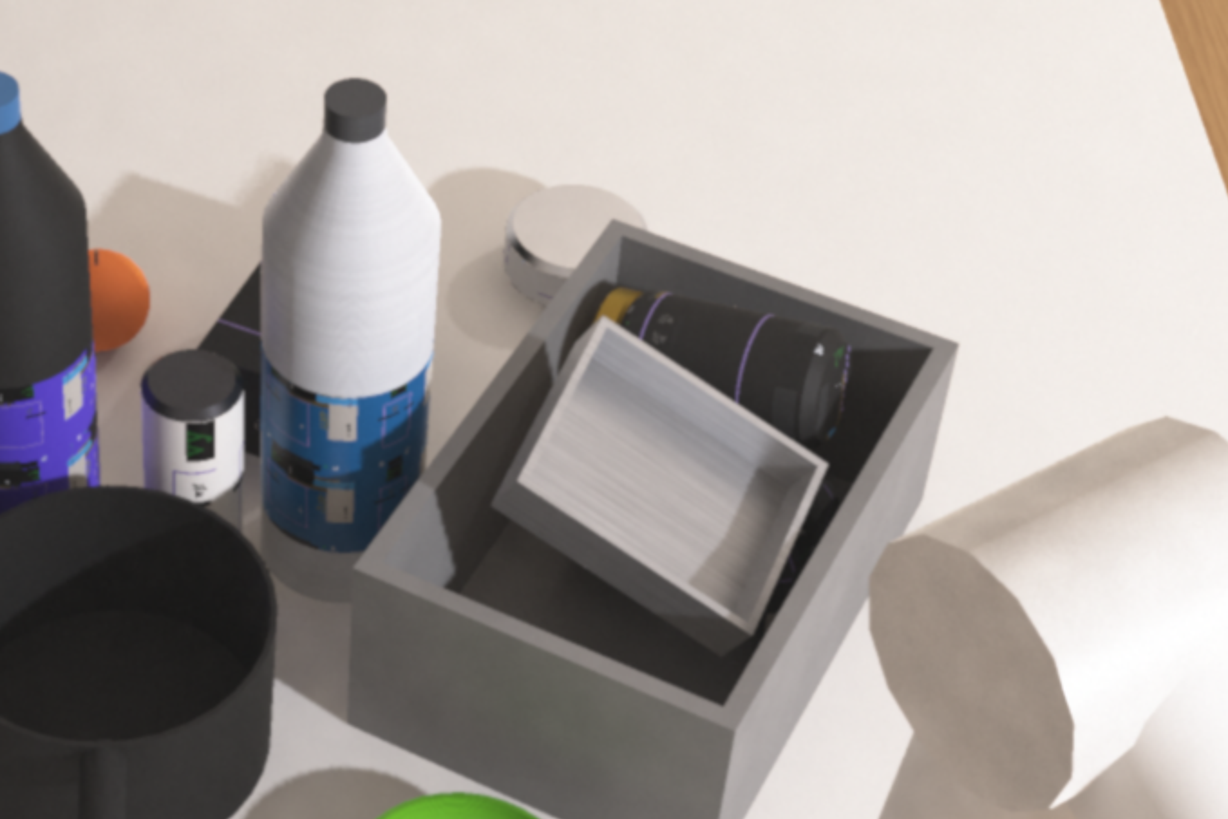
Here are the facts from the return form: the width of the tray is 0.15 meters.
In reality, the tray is 0.15 meters wide.
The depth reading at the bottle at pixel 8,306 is 1.41 meters.
